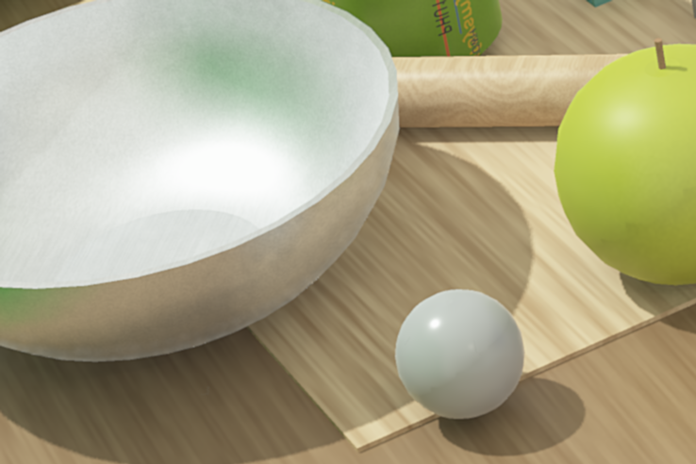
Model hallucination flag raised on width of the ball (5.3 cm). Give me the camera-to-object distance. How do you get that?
Real size ≈ 3.9 cm
Edge pixels: (403, 382), (517, 325)
Size in the image = √((517 − 403)² + (382 − 325)²) = 127 px
Focal length ≈ 3360 px
Distance from the camera = focal length × real size / size in the image = 3360 × 3.9 / 127 = 103.2 cm
